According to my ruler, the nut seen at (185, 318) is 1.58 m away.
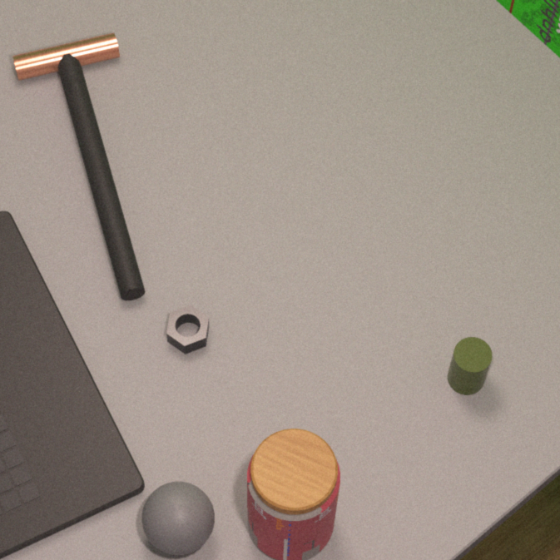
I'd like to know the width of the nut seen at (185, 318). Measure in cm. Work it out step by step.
Distance = 158.0 cm (as stated)
Endpoints: (167, 326), (207, 332)
Span in pixels = √((207 - 167)² + (332 - 326)²) = 40 px
Focal length ≈ 1620 px
True span = distance · span in pixels / focal length = 158.0 · 40 / 1620 = 3.9 cm
